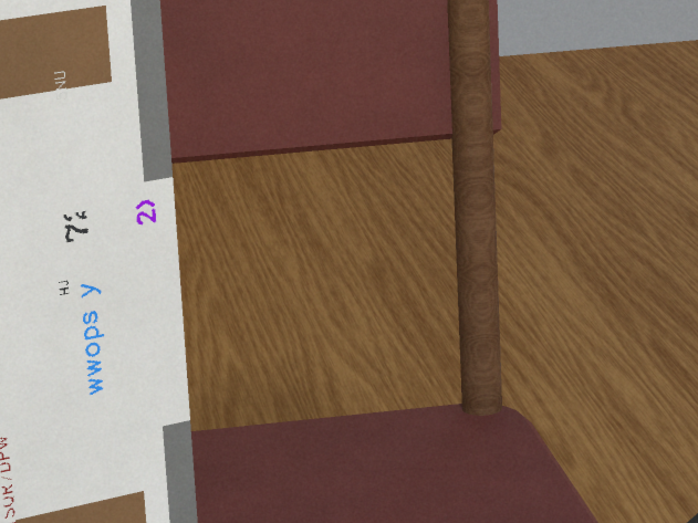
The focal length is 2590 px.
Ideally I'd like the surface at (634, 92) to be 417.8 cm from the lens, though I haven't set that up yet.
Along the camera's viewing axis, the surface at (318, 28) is 171 cm out.
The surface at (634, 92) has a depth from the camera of 464.7 cm.
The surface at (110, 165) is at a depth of 48.2 cm.
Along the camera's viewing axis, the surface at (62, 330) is 48.6 cm out.
